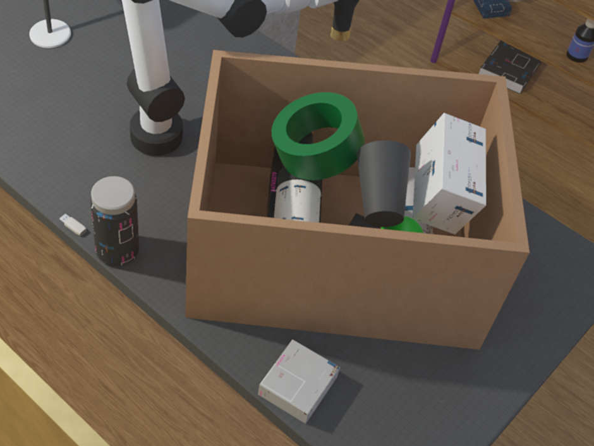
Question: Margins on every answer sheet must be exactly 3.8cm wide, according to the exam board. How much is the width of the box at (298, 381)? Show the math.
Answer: Depth ≈ 117.5 cm
Endpoints: (274, 364), (323, 396)
Span in pixels = √((323 − 274)² + (396 − 364)²) = 59 px
Focal length ≈ 920 px
True span = depth × span in pixels ÷ focal length = 117.5 × 59 ÷ 920 = 7.5 cm
